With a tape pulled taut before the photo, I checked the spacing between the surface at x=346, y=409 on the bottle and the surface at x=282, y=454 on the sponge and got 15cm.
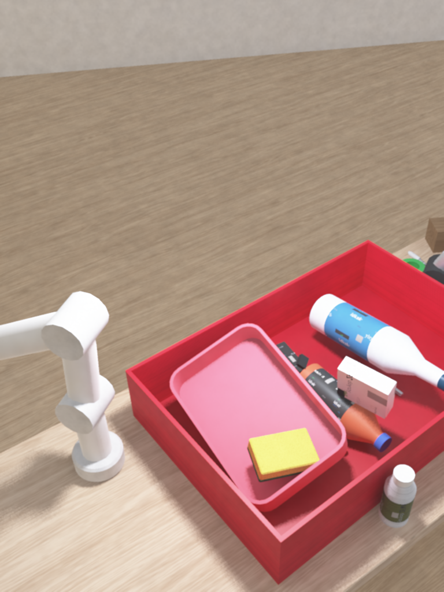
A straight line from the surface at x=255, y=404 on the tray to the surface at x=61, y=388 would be 115cm long.
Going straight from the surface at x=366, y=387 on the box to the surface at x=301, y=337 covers 29cm.
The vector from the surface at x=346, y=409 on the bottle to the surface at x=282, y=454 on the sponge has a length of 15cm.
